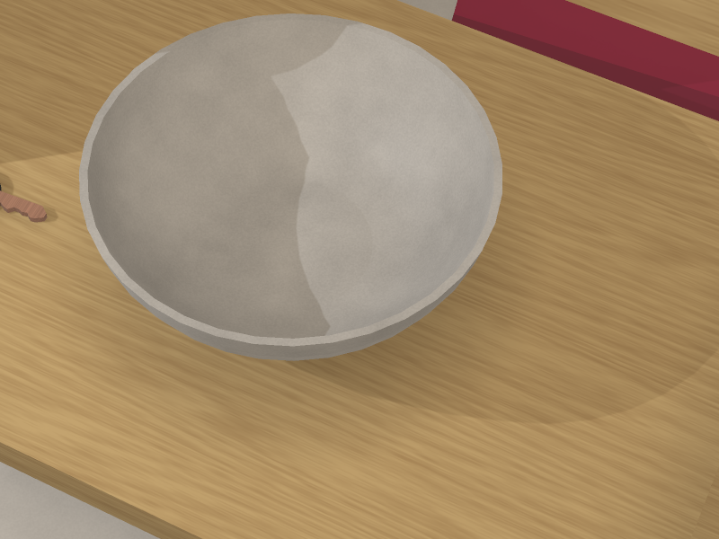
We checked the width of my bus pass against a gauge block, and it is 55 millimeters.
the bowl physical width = 148 millimeters
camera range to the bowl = 660 millimeters
